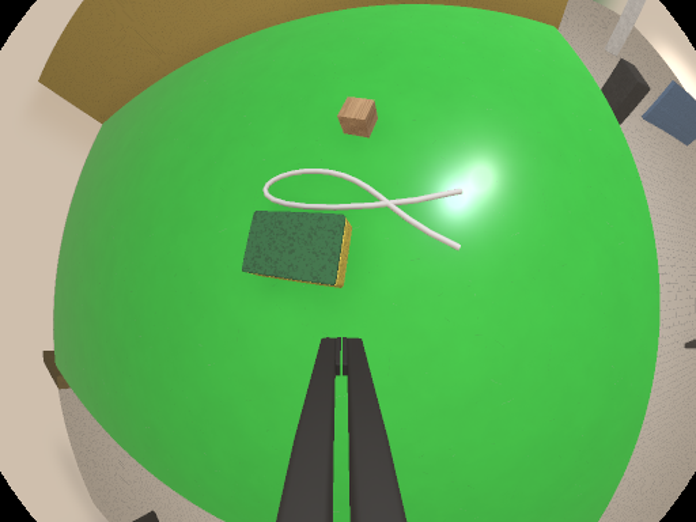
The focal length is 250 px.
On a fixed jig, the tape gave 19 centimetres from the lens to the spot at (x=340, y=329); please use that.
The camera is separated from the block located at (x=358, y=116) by 19.3 centimetres.
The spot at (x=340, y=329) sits 19 centimetres from the camera.
